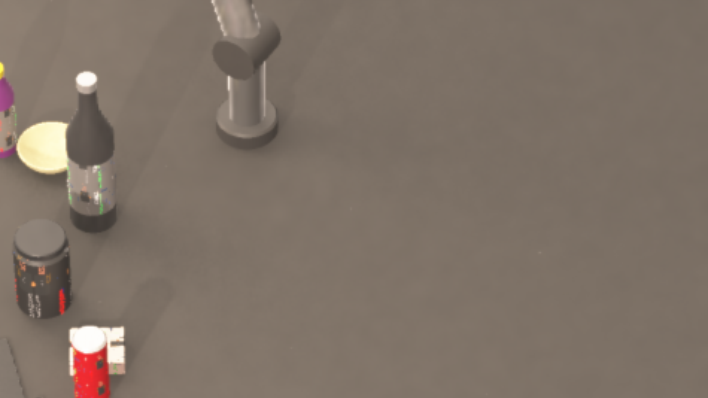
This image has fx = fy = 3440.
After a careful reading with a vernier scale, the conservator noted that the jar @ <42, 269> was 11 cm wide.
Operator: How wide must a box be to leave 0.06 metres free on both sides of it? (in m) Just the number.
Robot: 0.23
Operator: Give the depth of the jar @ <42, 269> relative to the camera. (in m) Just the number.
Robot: 7.04
